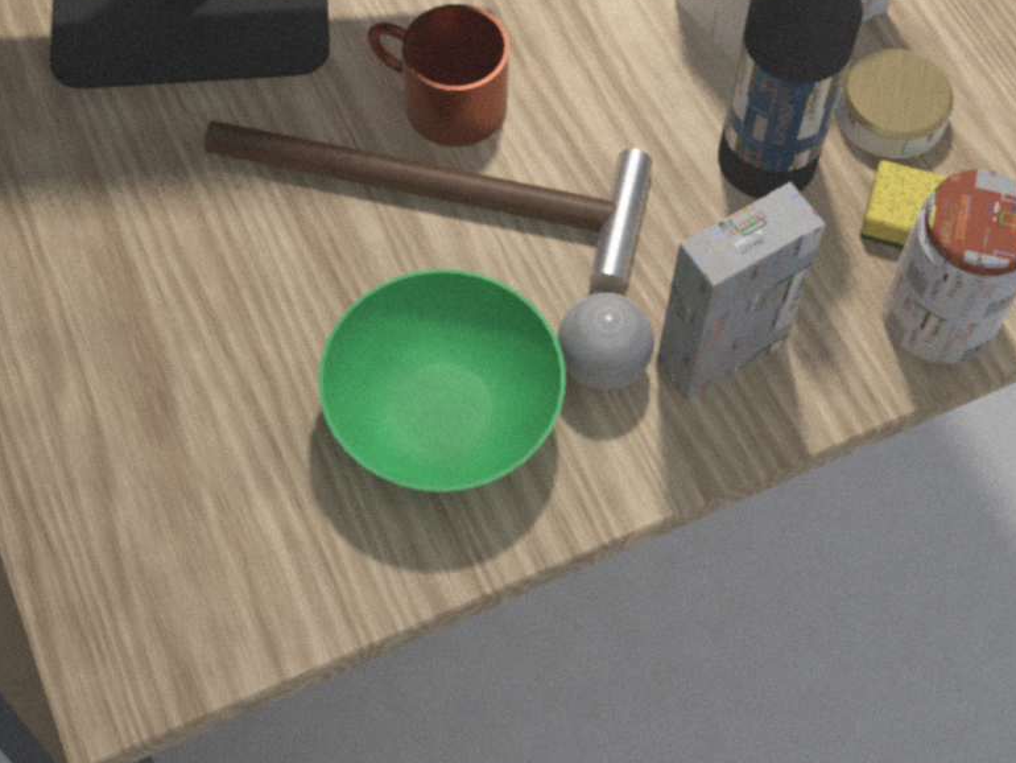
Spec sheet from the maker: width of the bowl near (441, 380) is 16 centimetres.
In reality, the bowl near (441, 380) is 16 centimetres wide.
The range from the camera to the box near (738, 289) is 111.7 centimetres.
